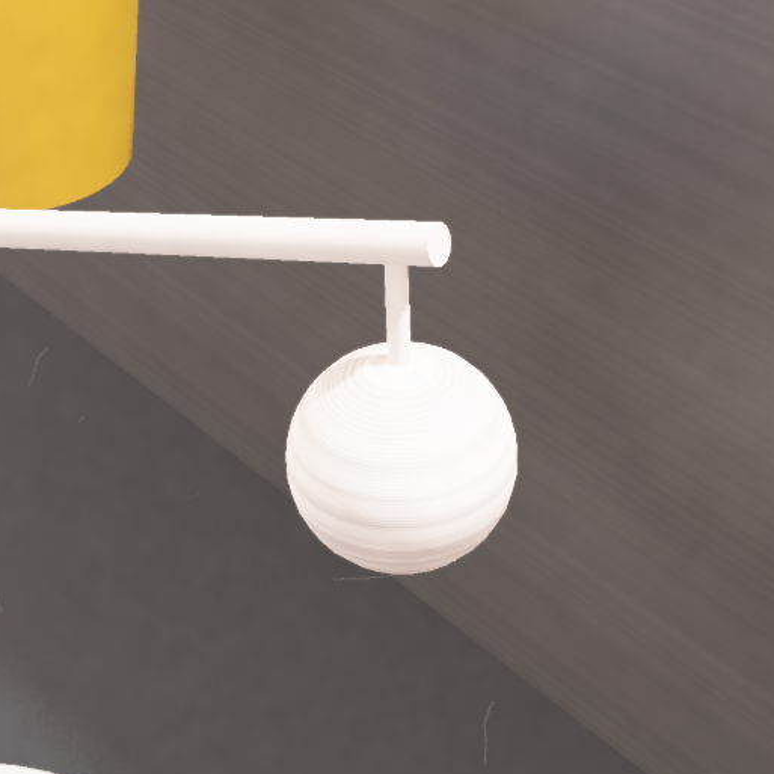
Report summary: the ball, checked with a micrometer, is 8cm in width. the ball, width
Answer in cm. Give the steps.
True span = 8.0 cm, as given
Answer: 8.0 cm
